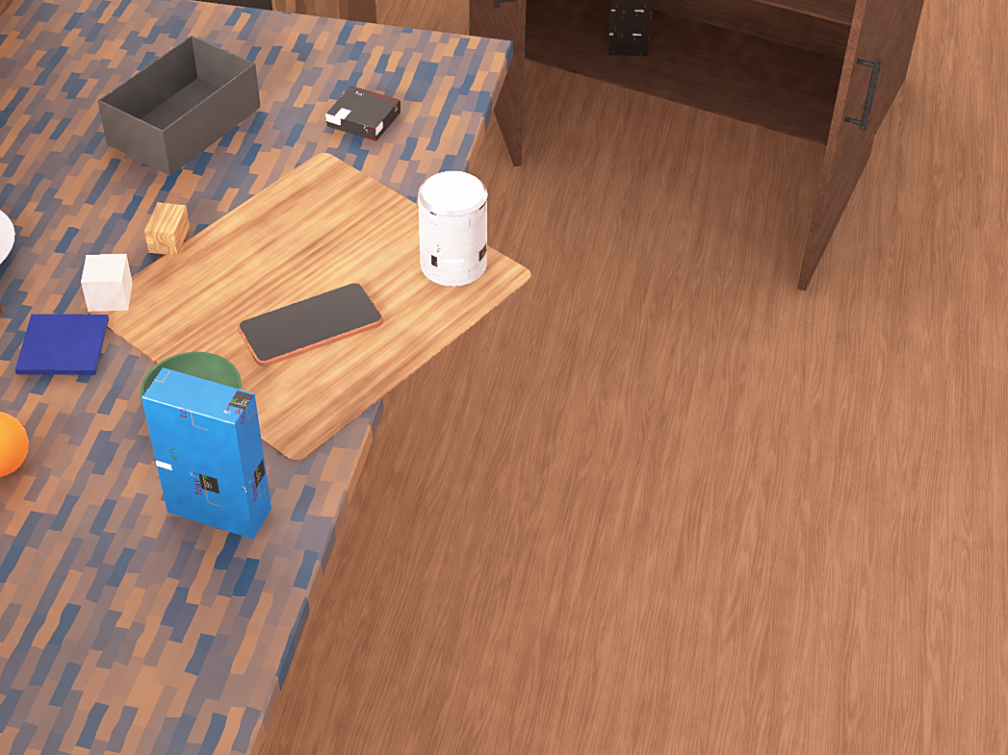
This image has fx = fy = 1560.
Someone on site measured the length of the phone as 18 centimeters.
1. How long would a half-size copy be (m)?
0.09 m
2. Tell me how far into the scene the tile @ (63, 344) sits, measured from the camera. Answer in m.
2.07 m
